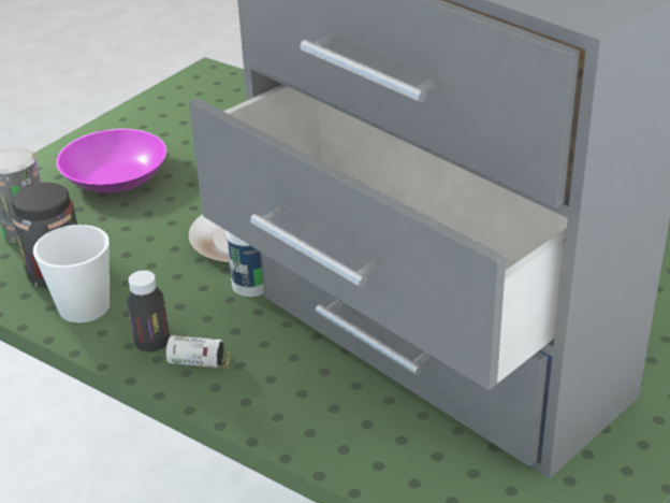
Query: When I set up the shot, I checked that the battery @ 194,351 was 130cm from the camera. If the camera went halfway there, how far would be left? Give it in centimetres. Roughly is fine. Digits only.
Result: 65
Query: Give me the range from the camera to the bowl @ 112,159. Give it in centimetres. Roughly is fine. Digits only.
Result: 171
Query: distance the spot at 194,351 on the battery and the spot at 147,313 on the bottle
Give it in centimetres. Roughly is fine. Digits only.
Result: 7
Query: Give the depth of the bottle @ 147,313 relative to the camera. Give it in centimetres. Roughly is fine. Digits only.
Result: 131
